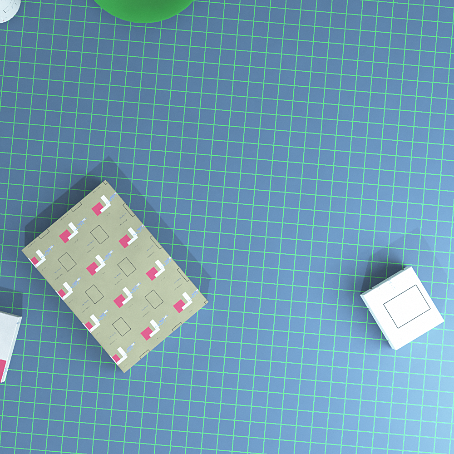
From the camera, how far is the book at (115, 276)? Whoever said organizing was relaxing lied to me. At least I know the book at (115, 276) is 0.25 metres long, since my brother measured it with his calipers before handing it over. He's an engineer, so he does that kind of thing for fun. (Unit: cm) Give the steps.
True span ≈ 25.0 cm, as given
Opposite edges: (63, 215), (165, 337)
Span in the image = sqrt((165 - 63)^2 + (337 - 215)^2) = 159 px
Focal length ≈ 1330 px
Distance = focal length * true span / span in the image = 1330 * 25.0 / 159 = 209.1 cm
